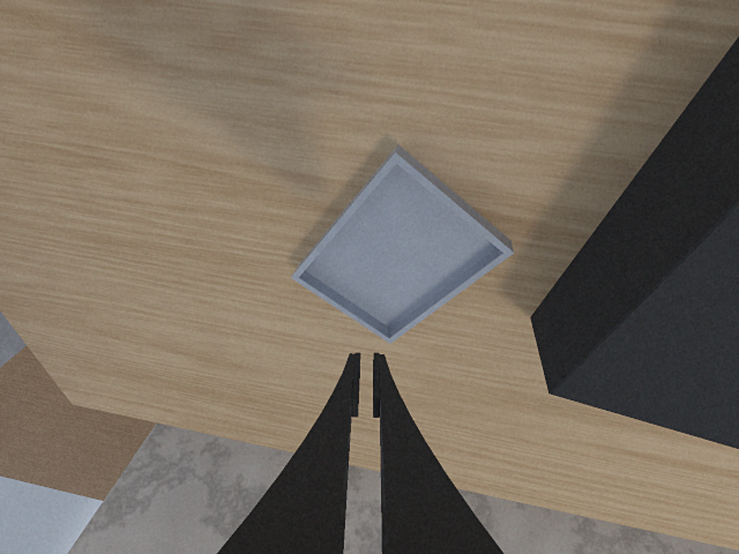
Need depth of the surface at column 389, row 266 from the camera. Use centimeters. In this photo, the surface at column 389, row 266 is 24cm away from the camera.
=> That's given as 24cm.
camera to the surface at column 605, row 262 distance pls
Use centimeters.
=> The camera is 18.6cm from the surface at column 605, row 262.
